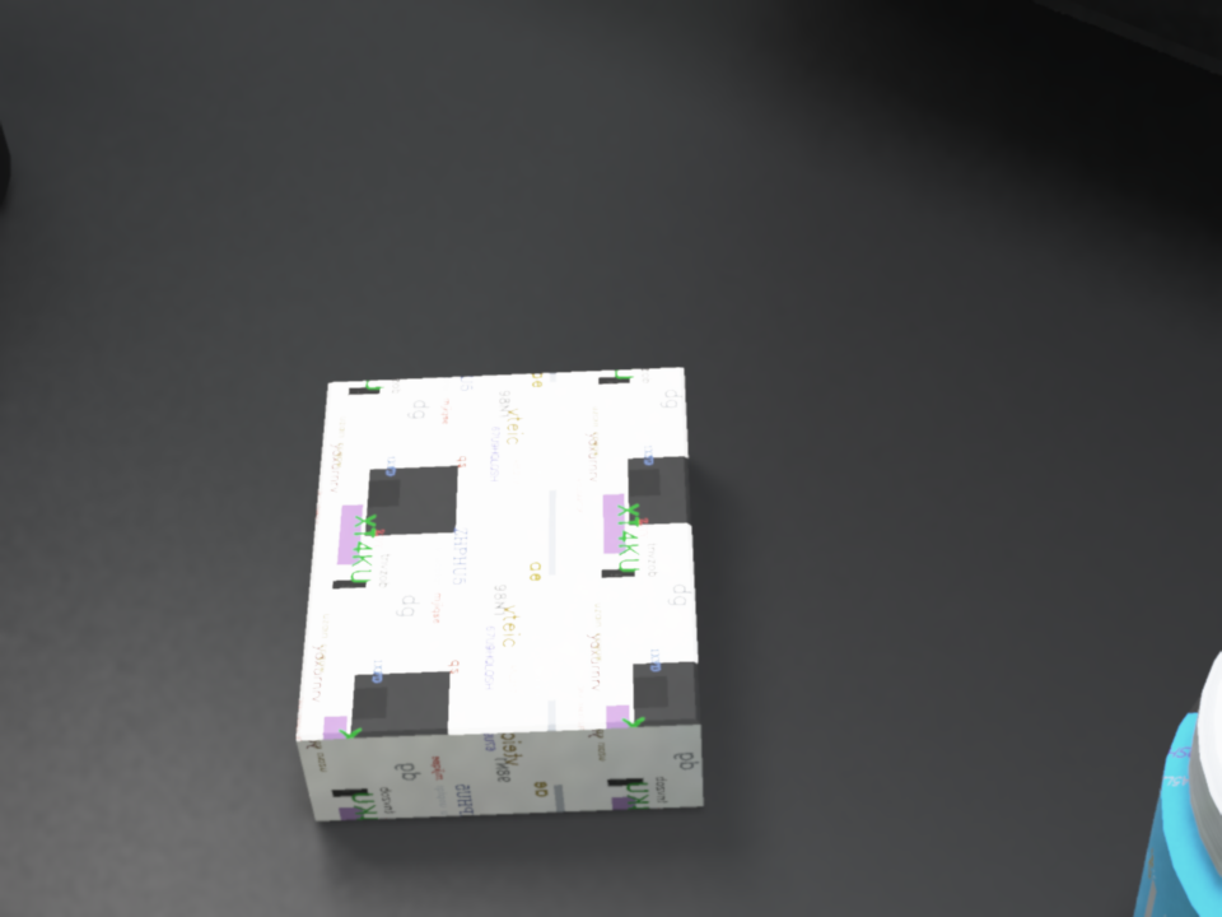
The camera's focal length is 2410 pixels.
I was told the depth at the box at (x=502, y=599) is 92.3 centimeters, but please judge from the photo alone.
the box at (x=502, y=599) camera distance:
45.8 centimeters
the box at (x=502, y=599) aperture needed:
7.3 centimeters
